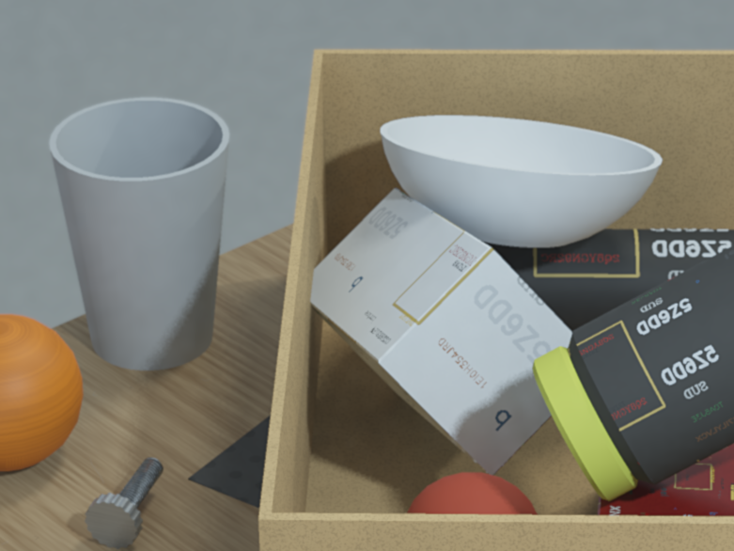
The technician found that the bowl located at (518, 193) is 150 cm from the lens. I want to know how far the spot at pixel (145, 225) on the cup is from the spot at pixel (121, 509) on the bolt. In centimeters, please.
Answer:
18.8
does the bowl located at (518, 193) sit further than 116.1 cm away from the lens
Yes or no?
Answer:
Yes.
